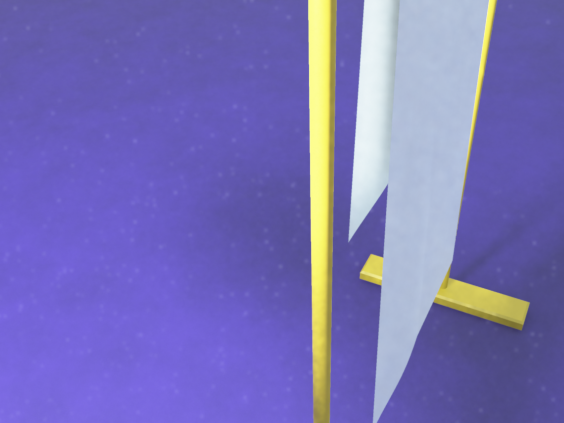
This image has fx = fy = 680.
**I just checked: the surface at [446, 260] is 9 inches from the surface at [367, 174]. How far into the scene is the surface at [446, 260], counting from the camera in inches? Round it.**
22 inches

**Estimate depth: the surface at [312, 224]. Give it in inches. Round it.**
11 inches

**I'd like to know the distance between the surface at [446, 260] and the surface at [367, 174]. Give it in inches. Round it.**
9 inches

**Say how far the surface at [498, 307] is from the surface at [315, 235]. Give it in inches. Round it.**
17 inches

